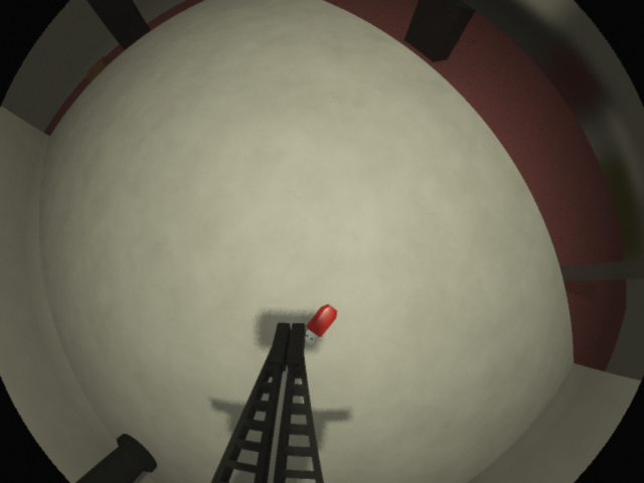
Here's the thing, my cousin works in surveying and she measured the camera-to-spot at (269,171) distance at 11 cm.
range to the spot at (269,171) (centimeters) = 11
